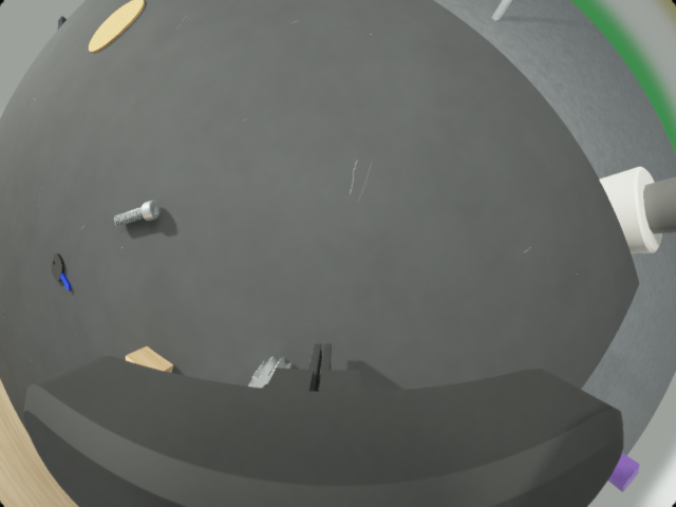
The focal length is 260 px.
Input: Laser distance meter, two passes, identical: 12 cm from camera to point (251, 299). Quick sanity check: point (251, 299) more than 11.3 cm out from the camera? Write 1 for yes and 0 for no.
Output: 1
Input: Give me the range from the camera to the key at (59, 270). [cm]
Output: 11.8 cm.
